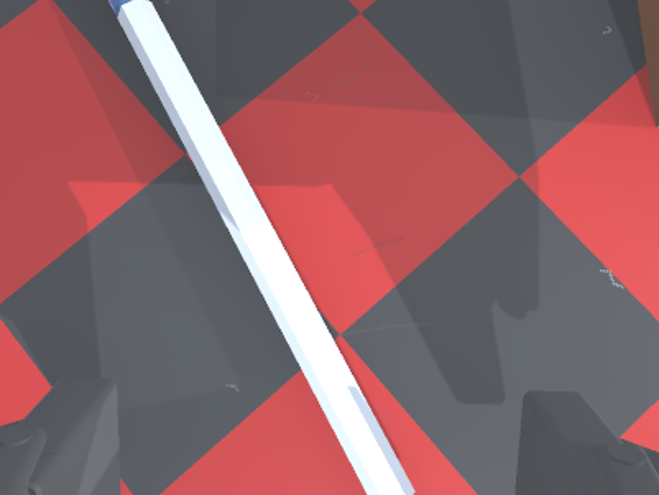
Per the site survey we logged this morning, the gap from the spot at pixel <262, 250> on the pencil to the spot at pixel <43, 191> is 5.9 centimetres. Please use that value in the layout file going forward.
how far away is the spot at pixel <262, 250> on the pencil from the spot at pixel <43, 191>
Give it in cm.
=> 5.9
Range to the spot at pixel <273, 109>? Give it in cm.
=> 16.9
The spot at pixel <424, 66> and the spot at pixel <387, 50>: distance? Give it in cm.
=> 1.1
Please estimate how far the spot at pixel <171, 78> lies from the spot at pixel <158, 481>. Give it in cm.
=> 9.5
